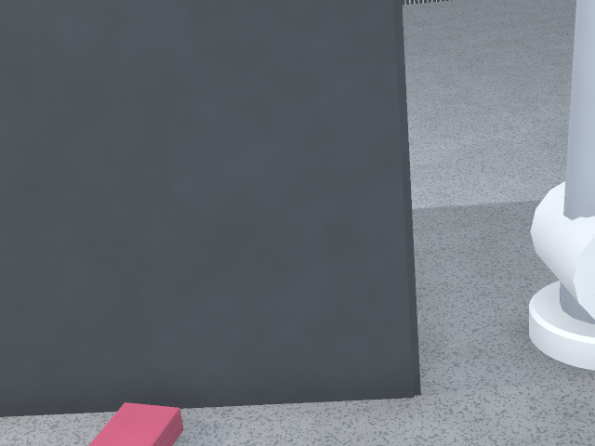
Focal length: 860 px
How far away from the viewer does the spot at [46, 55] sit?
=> Depth: 26.6 in.
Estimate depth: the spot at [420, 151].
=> Approximately 57.2 in.
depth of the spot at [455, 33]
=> 97.3 in or so.
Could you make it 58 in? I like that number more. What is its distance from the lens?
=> The depth is 97.3 in.
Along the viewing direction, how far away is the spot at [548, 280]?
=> 37.9 in from the camera.
